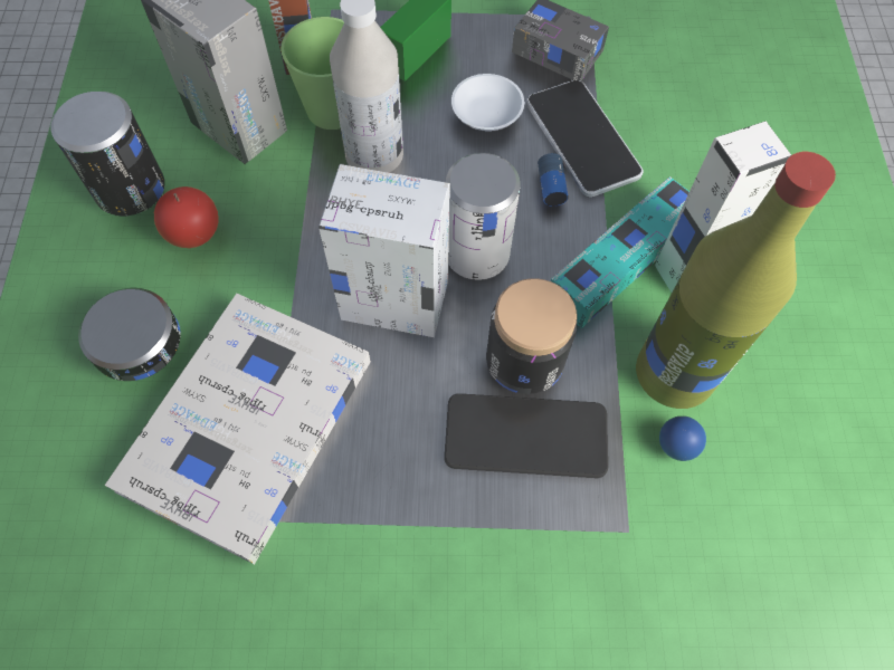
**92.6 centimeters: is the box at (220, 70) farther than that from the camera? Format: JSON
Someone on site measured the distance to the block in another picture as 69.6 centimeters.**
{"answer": false}

